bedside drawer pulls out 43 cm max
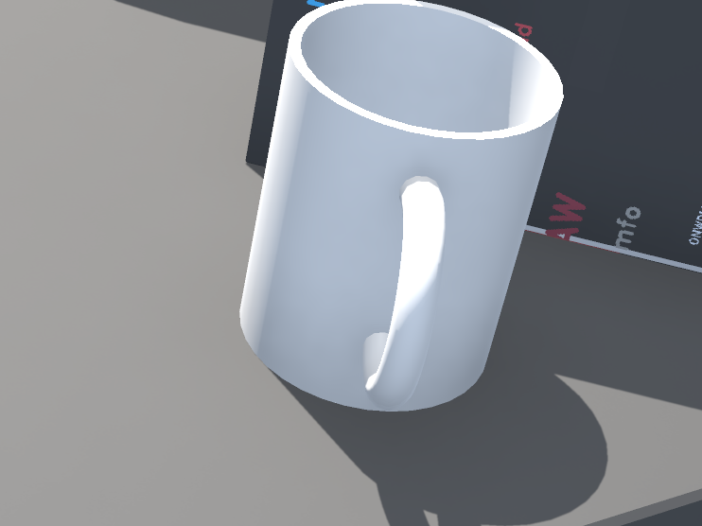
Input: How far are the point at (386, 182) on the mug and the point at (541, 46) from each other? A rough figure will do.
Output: Approximately 11 cm.
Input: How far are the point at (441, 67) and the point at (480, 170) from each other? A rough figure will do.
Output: Approximately 6 cm.
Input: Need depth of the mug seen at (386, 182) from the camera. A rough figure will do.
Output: Approximately 41 cm.
